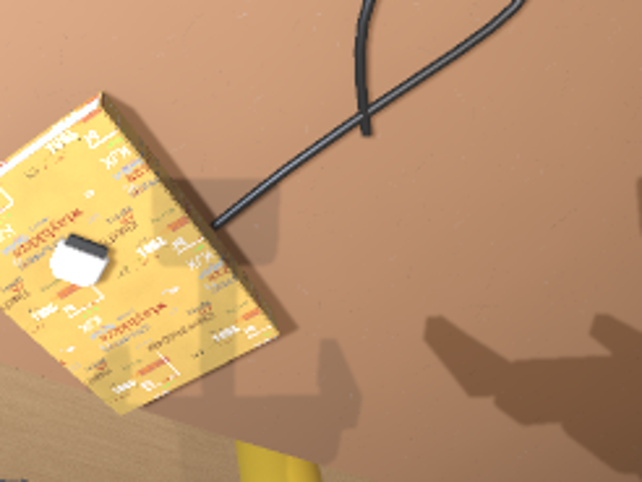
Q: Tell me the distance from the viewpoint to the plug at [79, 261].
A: 33.8 cm
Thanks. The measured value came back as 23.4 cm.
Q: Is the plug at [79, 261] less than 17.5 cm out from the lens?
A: no
